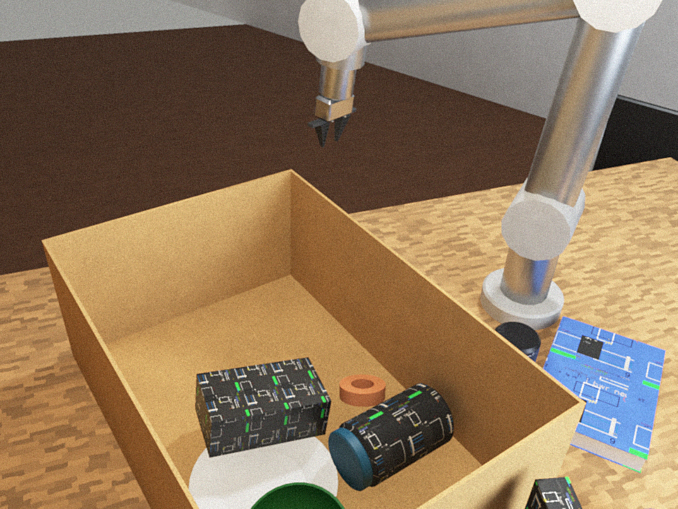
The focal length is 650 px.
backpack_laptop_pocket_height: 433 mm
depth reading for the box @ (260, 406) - 838 mm
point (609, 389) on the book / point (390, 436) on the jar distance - 374 mm
